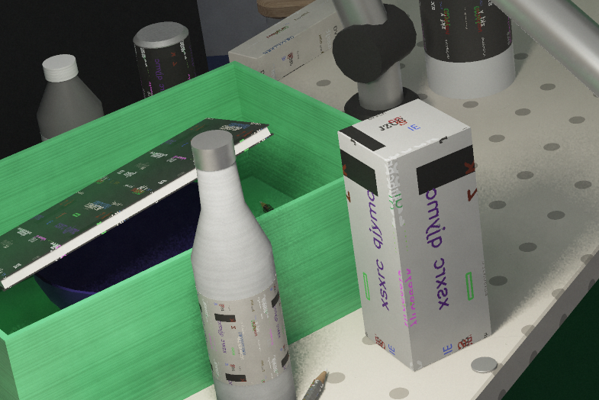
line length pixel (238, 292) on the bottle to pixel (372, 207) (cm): 13
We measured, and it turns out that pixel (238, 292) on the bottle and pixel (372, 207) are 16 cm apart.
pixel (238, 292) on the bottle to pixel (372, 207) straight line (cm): 16
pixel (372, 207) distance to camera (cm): 173
